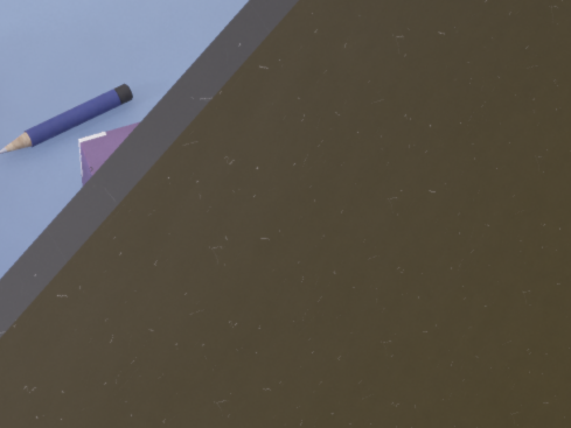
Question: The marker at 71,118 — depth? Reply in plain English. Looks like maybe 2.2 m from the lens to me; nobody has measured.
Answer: Roughly 2.55 m from the viewpoint.

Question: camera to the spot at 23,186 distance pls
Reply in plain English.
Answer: It's 2.54 m away.

